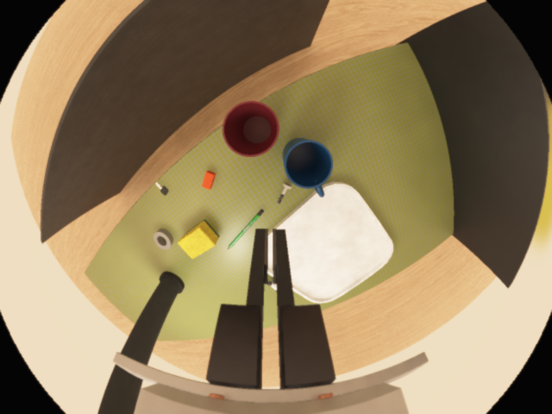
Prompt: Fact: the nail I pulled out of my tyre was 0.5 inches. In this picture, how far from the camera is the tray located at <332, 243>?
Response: Roughly 17.1 inches

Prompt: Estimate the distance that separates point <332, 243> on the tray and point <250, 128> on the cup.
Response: Roughly 12.8 inches

